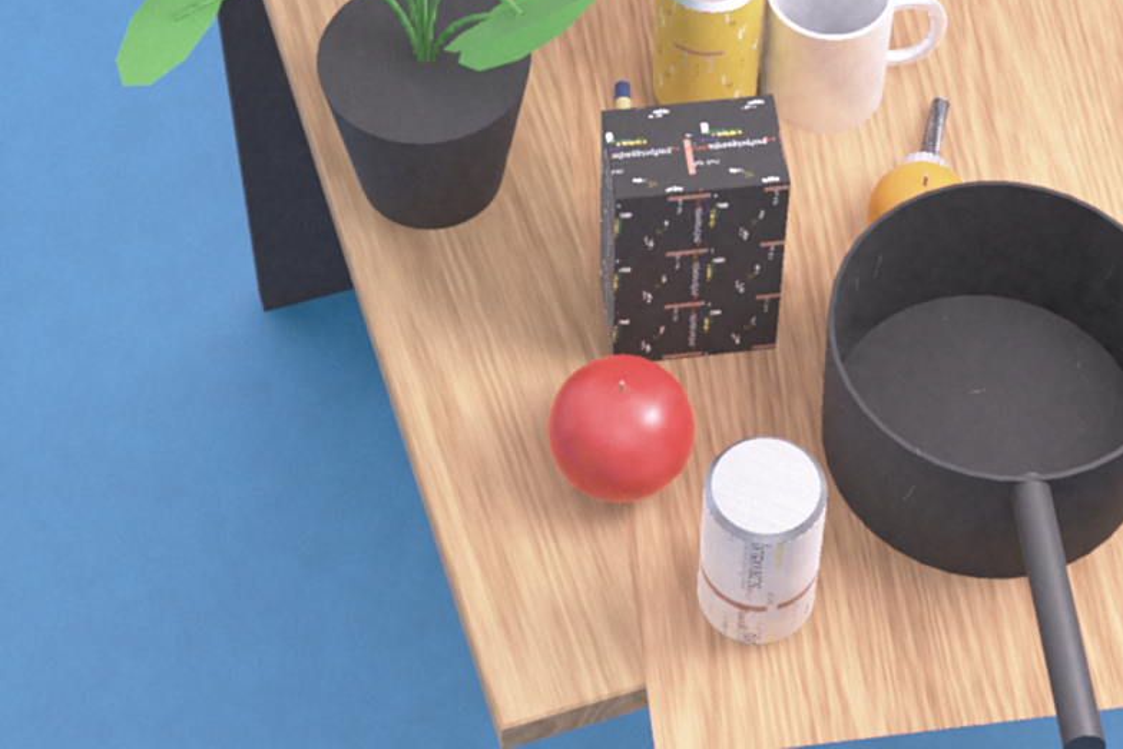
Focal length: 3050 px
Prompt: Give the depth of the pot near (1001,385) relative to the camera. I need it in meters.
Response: I'd say 1.81m.

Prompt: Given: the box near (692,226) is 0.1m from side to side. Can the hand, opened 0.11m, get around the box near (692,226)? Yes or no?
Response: yes

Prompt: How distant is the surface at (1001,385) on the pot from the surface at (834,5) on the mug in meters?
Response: I get 0.26m.

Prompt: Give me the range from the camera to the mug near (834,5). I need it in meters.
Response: 1.77m.

